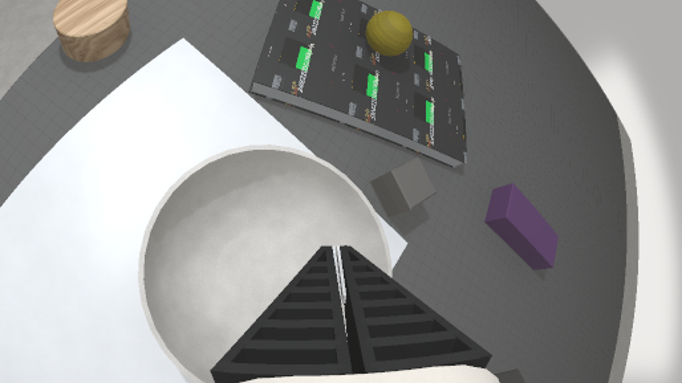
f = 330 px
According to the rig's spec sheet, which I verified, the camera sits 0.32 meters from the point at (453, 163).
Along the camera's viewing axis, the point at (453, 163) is 0.32 meters out.
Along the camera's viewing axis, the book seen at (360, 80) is 0.276 meters out.
